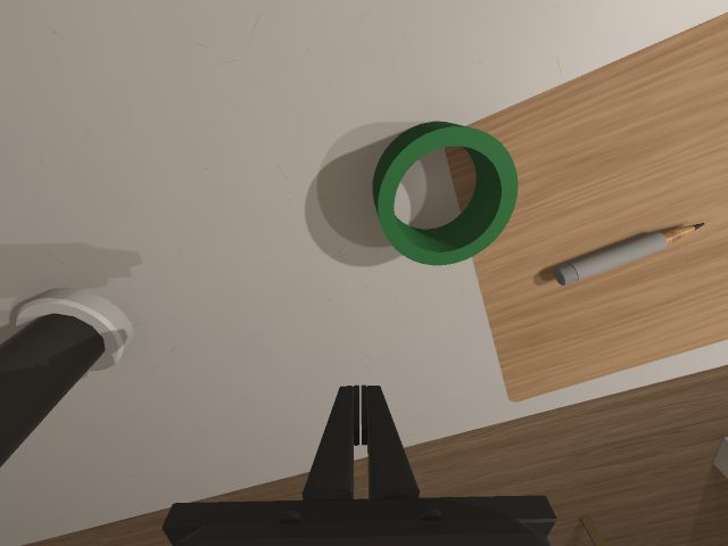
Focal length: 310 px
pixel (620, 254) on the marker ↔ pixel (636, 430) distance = 76.7 inches
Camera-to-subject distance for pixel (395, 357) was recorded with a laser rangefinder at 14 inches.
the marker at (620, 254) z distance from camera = 11.2 inches
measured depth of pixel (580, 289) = 12.7 inches
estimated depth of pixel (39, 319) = 10.8 inches
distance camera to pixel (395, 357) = 14 inches
